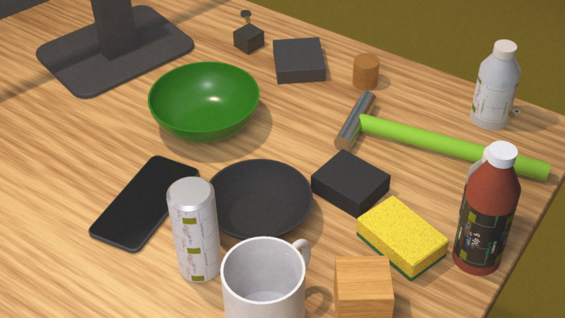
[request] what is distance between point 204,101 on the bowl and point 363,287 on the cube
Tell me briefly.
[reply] Around 44.3 centimetres, point to point.
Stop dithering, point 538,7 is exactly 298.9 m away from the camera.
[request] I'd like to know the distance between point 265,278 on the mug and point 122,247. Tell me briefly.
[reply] Looks like 19.2 centimetres.
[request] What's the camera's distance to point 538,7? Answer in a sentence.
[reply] About 298.9 centimetres, going by the photo. Is 298.9 m a typo?
